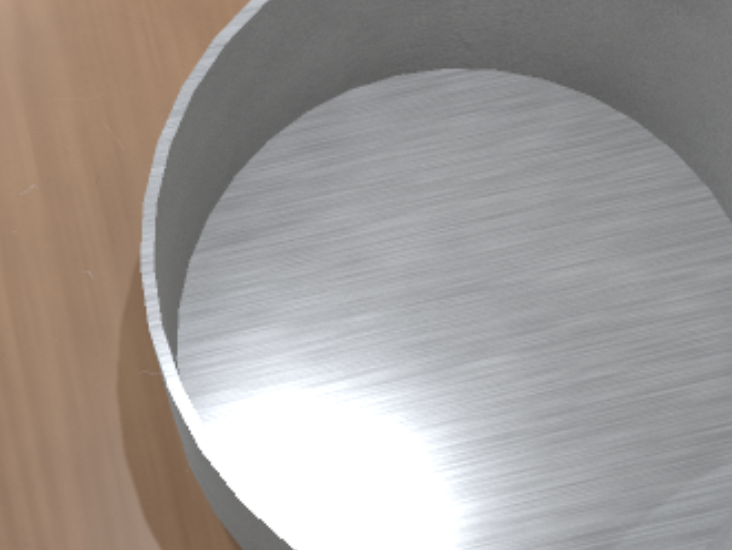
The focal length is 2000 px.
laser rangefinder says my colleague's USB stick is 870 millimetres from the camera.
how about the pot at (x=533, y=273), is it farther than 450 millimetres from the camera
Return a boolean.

True

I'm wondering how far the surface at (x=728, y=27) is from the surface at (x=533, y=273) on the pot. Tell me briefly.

About 94 millimetres apart.

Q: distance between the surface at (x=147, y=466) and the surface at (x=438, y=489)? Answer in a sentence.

My estimate is 77 millimetres.

